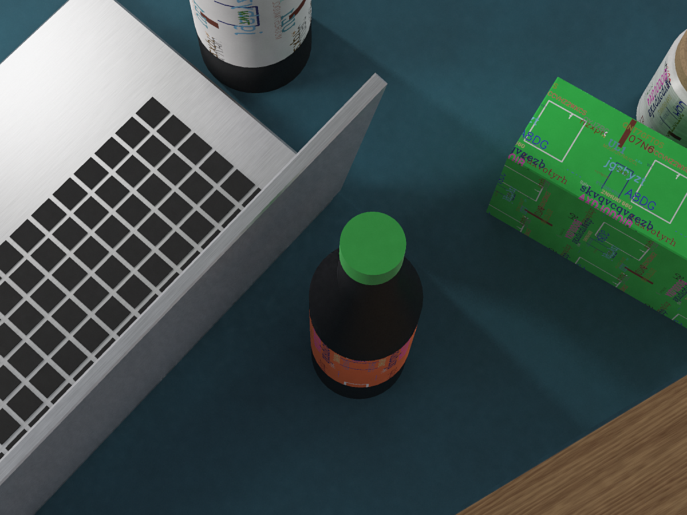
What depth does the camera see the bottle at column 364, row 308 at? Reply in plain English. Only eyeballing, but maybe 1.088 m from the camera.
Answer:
Relative to the camera, the bottle at column 364, row 308 sits at a depth of 0.605 m.
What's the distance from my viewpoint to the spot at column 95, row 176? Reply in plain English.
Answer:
Measured from the camera, the spot at column 95, row 176 is 0.795 m away.
